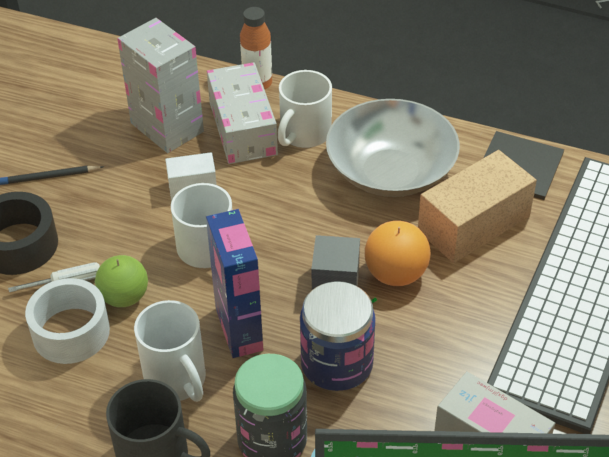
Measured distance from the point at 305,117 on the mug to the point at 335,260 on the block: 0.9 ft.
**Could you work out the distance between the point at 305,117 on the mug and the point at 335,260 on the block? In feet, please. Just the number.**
0.9

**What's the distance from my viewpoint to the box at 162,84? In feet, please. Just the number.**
5.4

